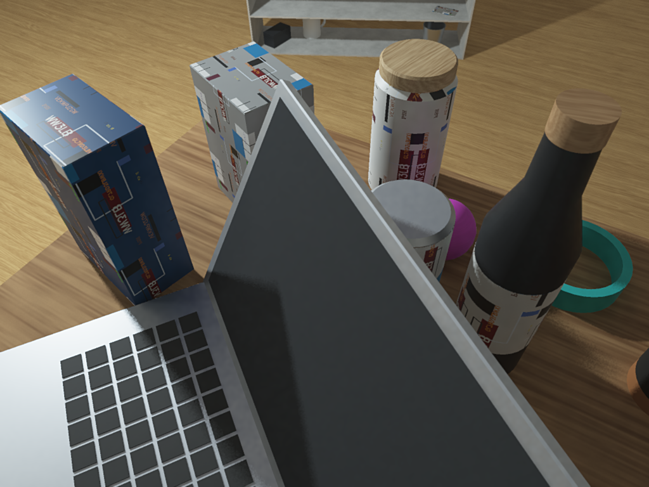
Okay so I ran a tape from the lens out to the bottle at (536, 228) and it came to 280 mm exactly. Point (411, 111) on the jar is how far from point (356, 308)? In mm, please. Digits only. 227
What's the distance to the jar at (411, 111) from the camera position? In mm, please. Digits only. 430
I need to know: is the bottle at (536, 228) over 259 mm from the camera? yes
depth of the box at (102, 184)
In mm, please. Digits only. 347
